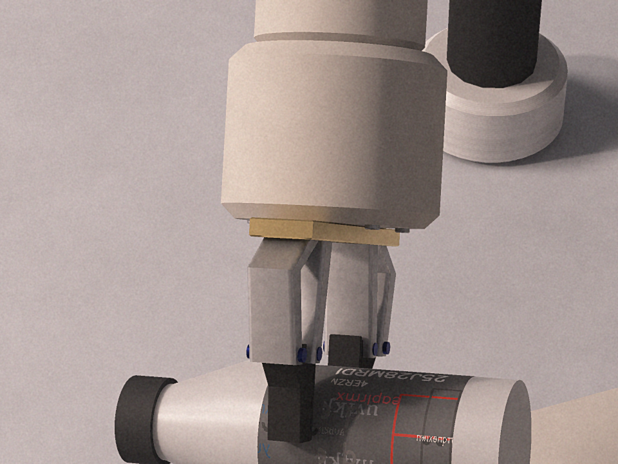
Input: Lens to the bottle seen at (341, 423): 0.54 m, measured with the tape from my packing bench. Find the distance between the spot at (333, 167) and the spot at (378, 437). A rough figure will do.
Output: 0.07 m.
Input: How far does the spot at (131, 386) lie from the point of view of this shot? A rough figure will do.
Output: 0.57 m.
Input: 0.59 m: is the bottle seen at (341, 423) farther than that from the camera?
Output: No.
